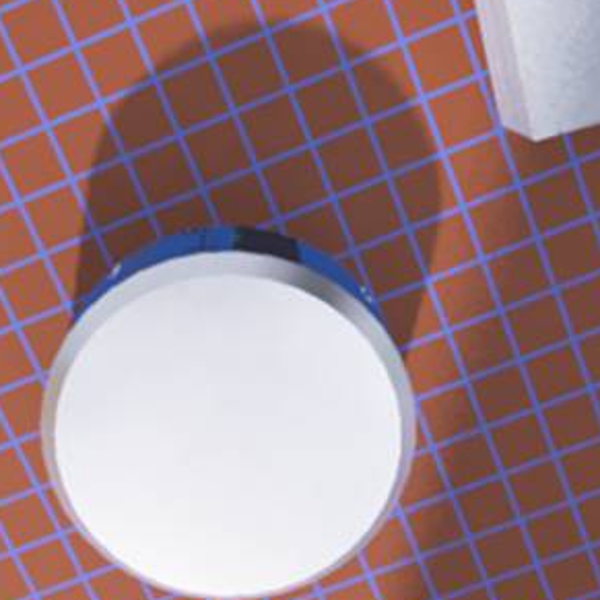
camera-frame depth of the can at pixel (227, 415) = 0.224m
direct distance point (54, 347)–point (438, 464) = 0.104m
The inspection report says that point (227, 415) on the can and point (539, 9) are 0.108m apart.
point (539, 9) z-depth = 0.206m
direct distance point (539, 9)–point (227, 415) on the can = 0.108m
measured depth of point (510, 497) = 0.273m
